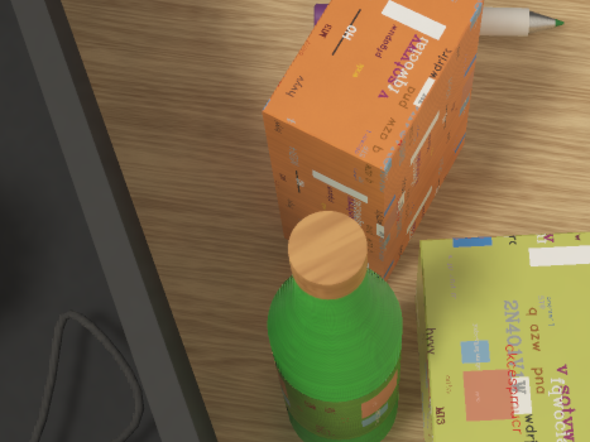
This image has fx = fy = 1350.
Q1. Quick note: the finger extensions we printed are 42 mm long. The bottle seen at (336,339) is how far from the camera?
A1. About 559 mm

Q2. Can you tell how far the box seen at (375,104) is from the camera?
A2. About 615 mm

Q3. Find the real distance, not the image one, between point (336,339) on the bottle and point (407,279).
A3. About 196 mm

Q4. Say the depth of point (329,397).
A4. About 600 mm

